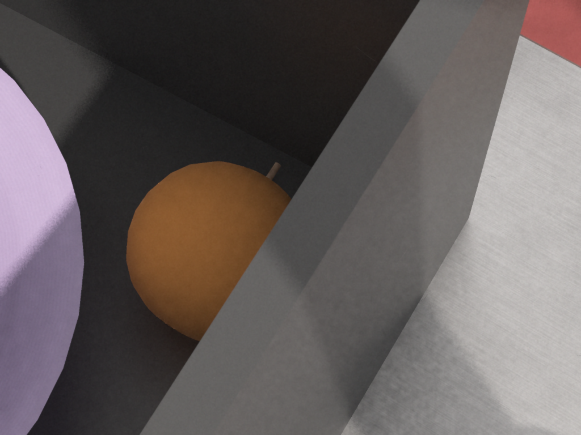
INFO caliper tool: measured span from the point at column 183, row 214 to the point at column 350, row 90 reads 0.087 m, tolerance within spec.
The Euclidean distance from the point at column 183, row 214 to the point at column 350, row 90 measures 0.087 m.
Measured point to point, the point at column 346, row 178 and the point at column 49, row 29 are 0.36 m apart.
